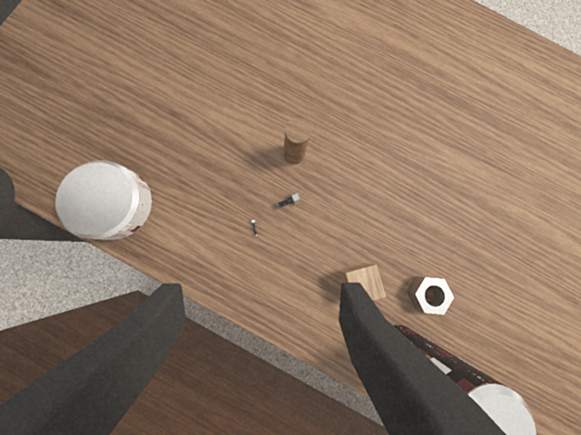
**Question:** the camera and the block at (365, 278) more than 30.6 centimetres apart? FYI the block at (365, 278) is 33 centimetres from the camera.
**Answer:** yes

